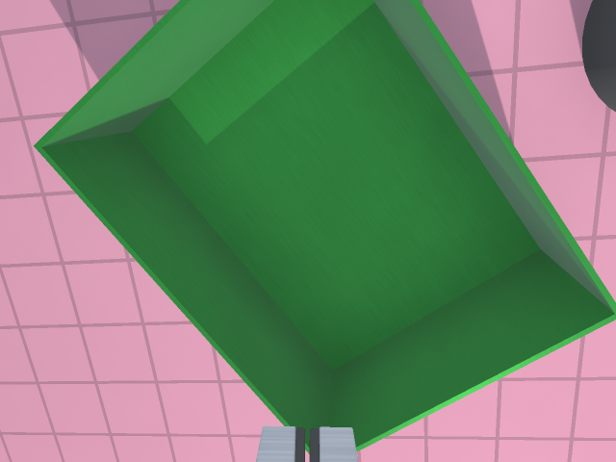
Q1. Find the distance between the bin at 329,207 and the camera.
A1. 215mm or so.

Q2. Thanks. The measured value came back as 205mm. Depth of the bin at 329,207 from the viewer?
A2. The answer is 205mm.

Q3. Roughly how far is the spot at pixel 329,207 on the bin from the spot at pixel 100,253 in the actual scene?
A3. I get 125mm.

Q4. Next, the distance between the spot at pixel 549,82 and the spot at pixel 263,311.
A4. 161mm

